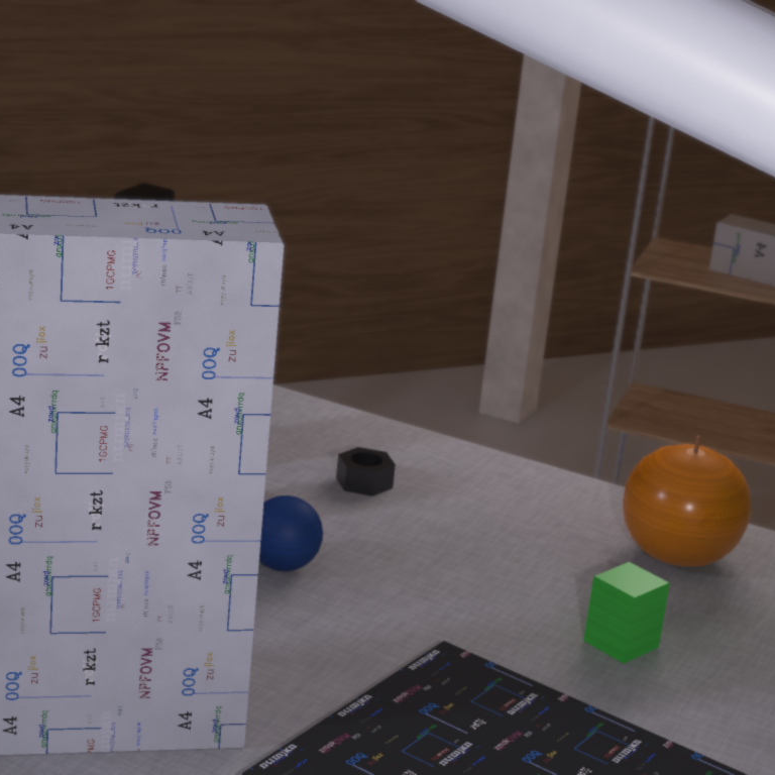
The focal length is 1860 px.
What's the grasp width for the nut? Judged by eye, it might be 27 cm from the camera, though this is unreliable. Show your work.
Distance ≈ 115.9 cm
Endpoints: (337, 466), (394, 476)
Span in pixels = √((394 − 337)² + (476 − 466)²) = 58 px
Physical span = distance × span in pixels / focal length = 115.9 × 58 / 1860 = 3.6 cm
